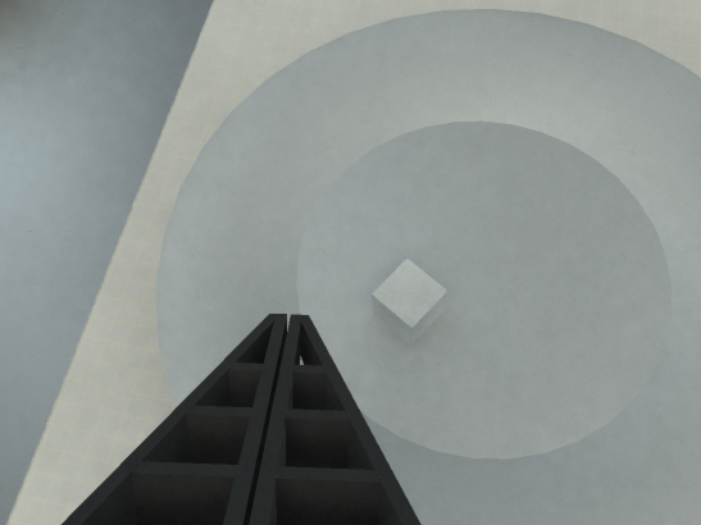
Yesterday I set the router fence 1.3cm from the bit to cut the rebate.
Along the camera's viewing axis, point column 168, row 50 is 123.2cm out.
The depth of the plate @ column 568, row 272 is 26.4cm.
